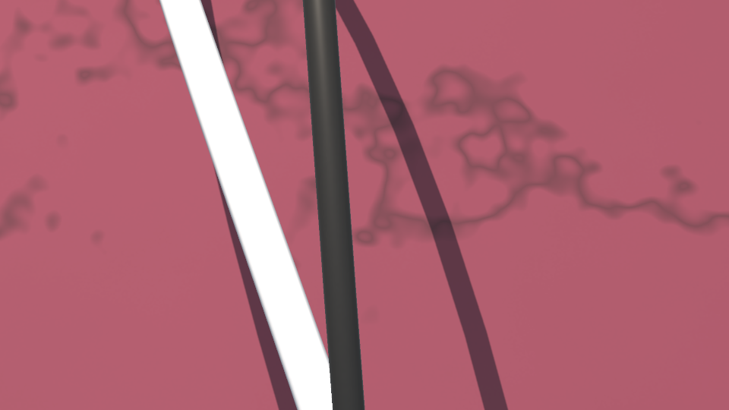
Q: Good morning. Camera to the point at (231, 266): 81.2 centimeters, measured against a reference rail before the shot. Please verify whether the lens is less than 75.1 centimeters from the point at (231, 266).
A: no
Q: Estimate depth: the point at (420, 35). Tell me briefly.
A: It's 85.1 centimeters away.
